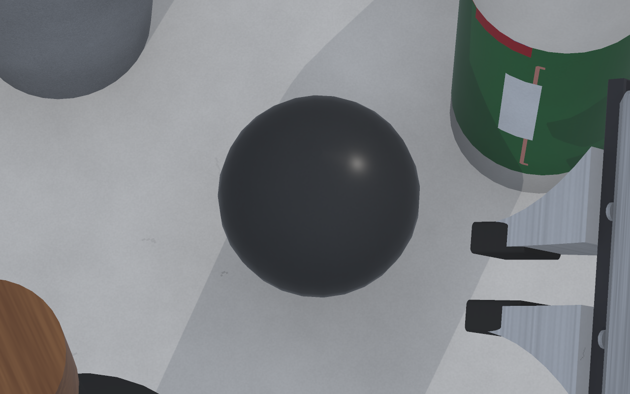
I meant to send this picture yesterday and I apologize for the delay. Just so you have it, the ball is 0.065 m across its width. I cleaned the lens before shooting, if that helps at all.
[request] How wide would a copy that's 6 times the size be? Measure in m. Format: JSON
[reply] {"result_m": 0.39}
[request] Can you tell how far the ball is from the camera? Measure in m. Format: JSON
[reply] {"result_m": 0.609}
